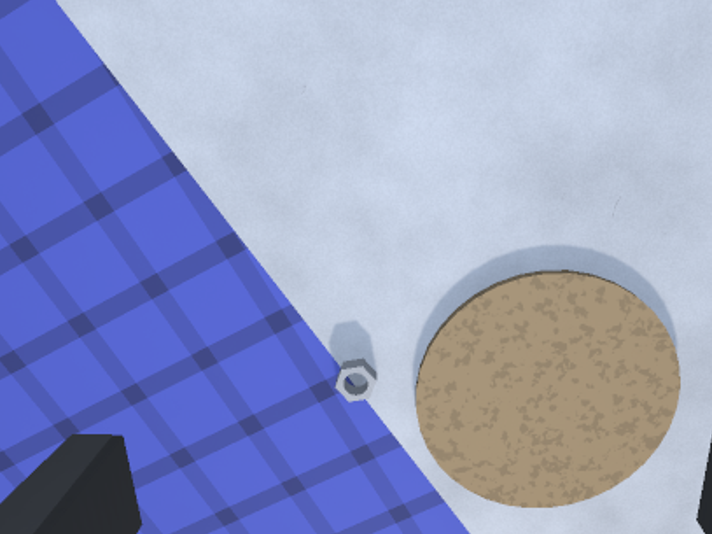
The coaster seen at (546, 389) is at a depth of 8.6 inches.
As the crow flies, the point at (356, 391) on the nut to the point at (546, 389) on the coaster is 2.7 inches.
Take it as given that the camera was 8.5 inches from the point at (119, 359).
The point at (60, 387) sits 8.7 inches from the camera.
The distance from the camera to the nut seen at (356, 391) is 8.3 inches.
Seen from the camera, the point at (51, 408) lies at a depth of 8.8 inches.
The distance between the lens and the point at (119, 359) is 8.5 inches.
